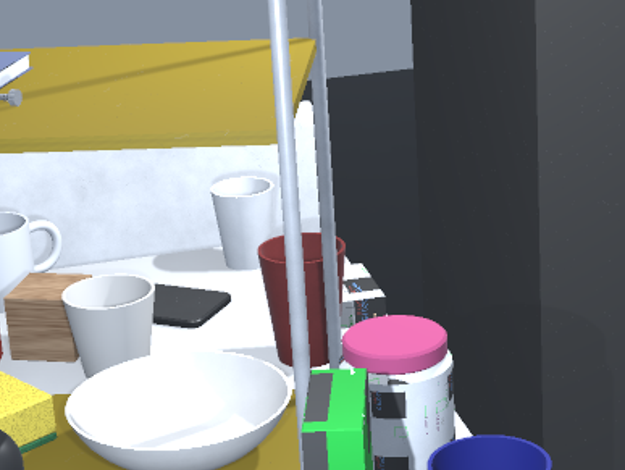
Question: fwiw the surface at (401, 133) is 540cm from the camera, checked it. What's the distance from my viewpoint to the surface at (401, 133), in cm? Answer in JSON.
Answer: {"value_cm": 540}

